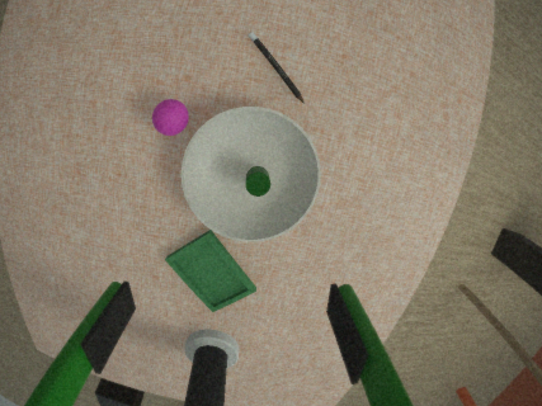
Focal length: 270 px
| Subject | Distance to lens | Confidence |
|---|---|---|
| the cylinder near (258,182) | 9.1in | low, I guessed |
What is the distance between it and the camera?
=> 11in.
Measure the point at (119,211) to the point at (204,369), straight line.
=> 9.9in.
